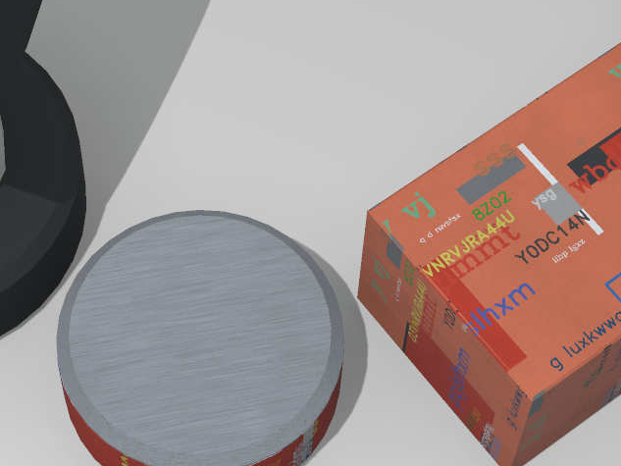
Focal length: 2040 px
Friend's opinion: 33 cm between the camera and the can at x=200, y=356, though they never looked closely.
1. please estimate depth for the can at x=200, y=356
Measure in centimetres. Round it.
Close to 59 cm.
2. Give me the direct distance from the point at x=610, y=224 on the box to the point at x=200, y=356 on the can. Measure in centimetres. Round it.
Roughly 12 cm.
